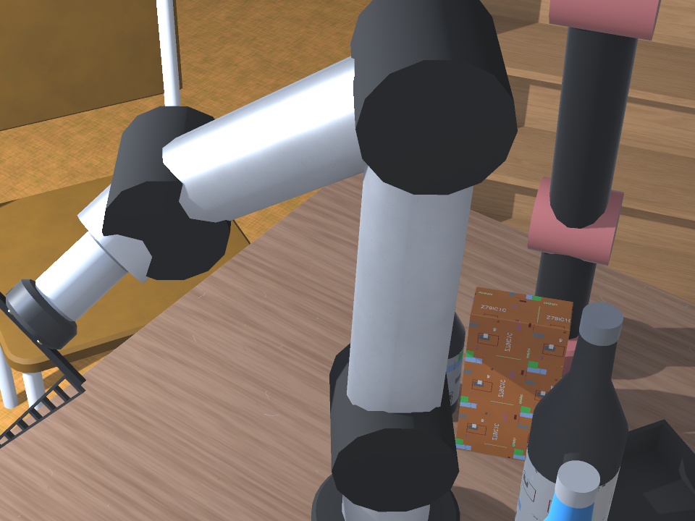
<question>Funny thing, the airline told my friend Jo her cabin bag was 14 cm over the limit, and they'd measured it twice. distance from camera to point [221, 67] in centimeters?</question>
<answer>around 337 cm</answer>
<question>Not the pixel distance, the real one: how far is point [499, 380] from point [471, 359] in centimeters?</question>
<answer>around 3 cm</answer>
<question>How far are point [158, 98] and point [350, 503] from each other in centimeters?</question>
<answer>around 235 cm</answer>
